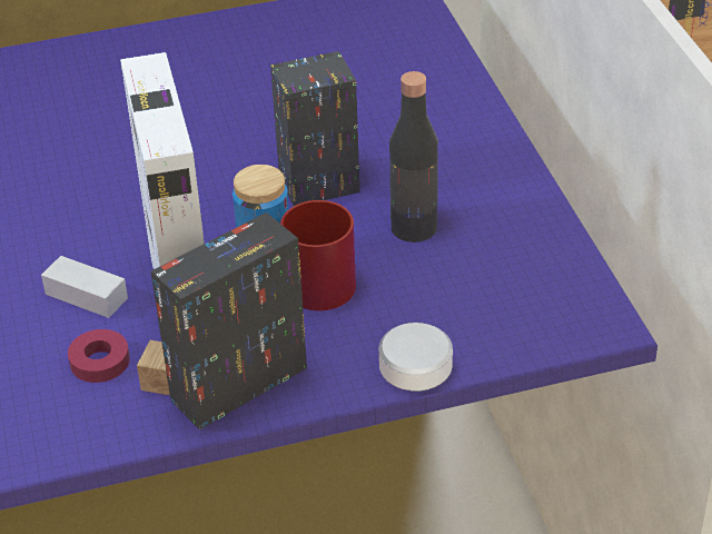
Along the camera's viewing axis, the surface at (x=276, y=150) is 211 centimeters out.
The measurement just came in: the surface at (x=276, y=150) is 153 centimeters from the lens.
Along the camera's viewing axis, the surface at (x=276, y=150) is 153 centimeters out.
